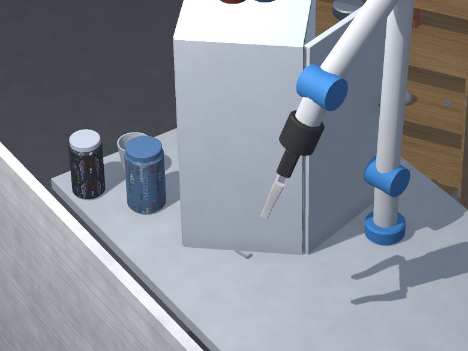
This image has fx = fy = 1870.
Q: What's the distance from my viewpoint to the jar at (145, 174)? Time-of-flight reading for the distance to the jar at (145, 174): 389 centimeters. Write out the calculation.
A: Depth ≈ 389.0 cm (given)
There's nothing to calculate: the depth is 389.0 cm.
